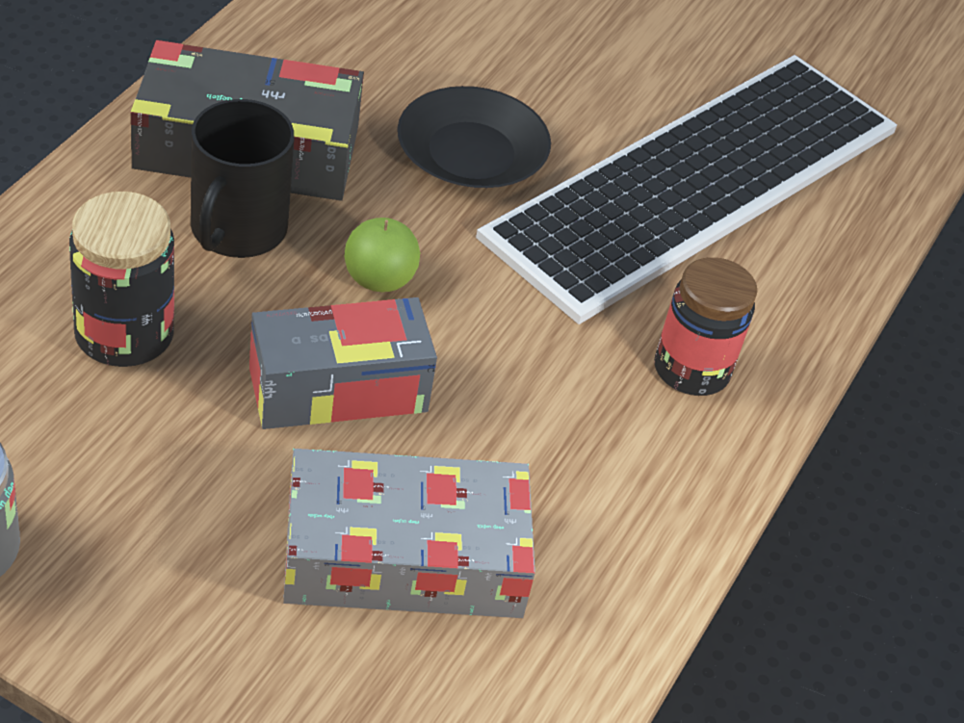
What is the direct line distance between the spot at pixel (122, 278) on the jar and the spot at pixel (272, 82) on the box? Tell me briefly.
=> ~0.32 m
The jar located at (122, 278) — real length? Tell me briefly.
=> It's 0.14 m long.
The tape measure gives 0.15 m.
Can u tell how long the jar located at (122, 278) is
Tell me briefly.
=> 0.15 m end to end.
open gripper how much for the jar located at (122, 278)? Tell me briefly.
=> 0.08 m
